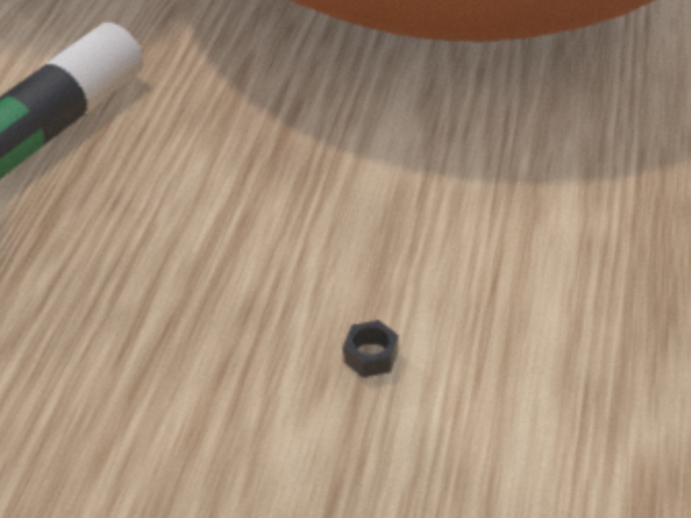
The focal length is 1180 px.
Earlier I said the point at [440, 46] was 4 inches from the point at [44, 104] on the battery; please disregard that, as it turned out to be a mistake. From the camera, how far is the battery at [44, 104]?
about 10.5 inches
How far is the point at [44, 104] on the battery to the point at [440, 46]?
about 3.9 inches
